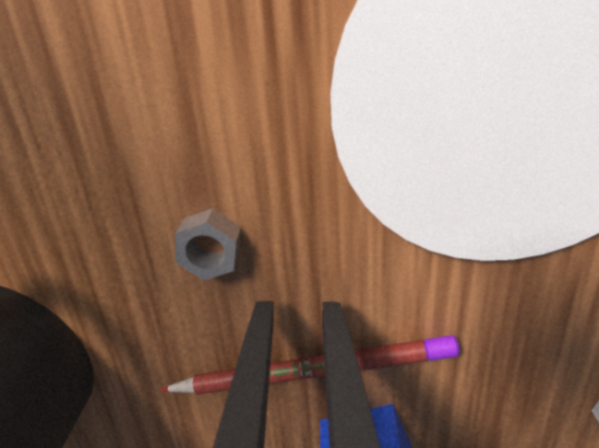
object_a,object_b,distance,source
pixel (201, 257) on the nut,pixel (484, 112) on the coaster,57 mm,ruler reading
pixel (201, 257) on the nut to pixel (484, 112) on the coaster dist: 57 mm
